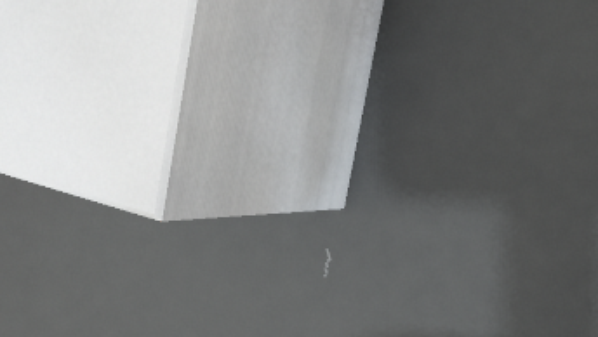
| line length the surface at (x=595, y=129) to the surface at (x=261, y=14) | 2.1 inches |
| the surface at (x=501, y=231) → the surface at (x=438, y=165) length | 0.6 inches |
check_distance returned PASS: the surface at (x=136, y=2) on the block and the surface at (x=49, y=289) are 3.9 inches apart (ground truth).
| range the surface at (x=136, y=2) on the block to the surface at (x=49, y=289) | 3.9 inches |
